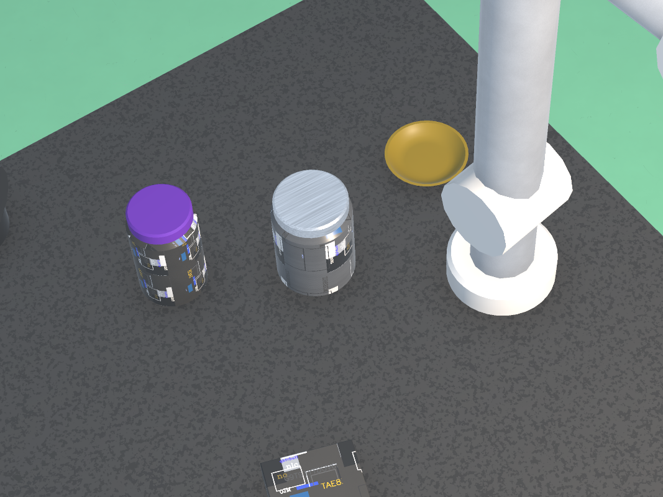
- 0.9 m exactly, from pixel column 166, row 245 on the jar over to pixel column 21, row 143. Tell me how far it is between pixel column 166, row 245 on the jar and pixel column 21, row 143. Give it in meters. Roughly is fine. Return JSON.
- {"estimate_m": 0.9}
